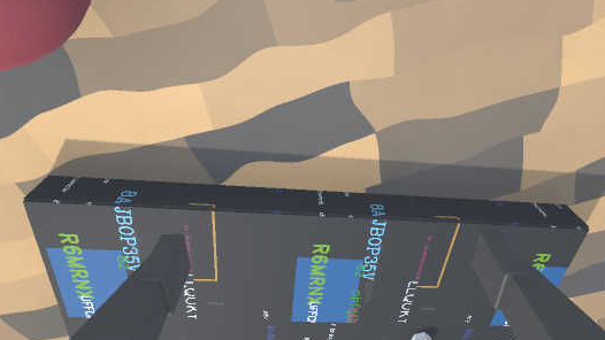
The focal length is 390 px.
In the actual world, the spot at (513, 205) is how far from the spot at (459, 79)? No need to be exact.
0.07 metres
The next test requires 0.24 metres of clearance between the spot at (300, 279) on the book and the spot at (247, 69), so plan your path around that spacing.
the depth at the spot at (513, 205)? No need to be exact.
0.19 metres
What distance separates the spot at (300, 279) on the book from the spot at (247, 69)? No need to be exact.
0.1 metres
